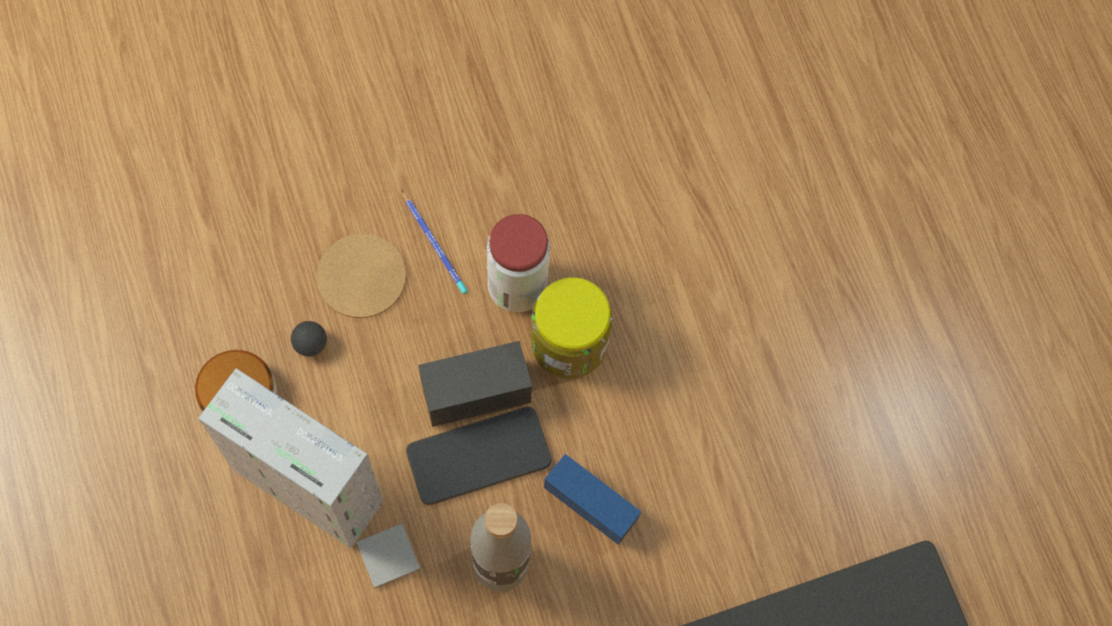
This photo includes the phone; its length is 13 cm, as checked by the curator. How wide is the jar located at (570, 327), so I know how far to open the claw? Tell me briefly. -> 7 cm wide.
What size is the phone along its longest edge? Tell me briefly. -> 13 cm end to end.
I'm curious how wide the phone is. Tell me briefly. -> 6 cm wide.
